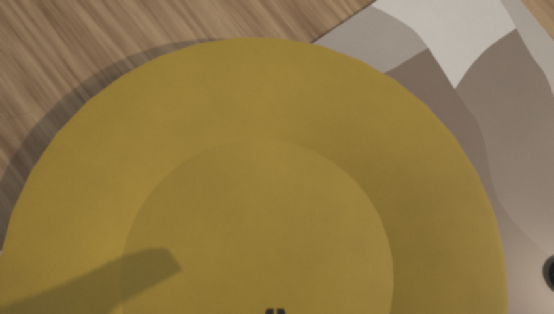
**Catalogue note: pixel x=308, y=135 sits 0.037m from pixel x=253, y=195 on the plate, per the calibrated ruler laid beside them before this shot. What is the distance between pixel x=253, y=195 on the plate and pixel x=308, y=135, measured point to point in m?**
0.037

